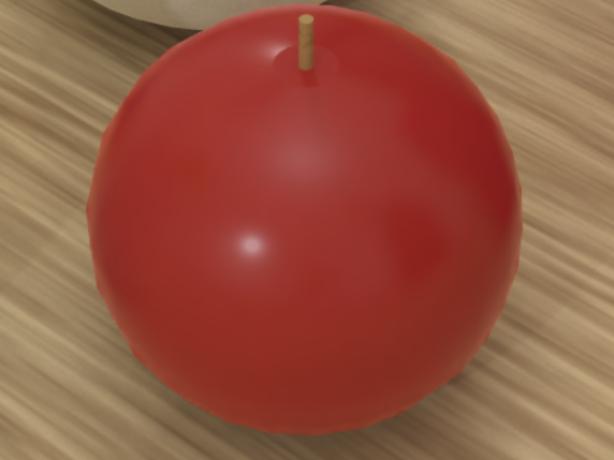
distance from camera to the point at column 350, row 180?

31 cm

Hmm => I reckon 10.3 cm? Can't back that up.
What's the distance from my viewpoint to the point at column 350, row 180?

31 cm

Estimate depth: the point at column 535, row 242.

39.6 cm

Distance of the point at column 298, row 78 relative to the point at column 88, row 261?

9.1 cm

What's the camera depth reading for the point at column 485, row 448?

35.7 cm

